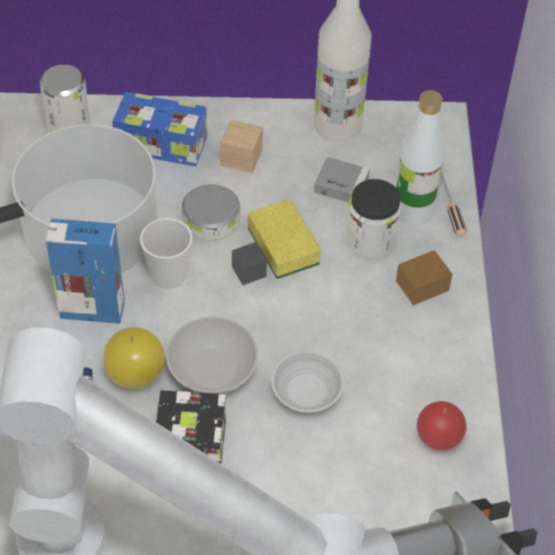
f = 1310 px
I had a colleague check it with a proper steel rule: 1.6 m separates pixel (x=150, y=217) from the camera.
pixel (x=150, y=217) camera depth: 1.6 m
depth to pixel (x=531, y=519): 1.61 m
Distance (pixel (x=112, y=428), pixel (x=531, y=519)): 0.67 m
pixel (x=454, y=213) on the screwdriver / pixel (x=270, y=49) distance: 1.2 m
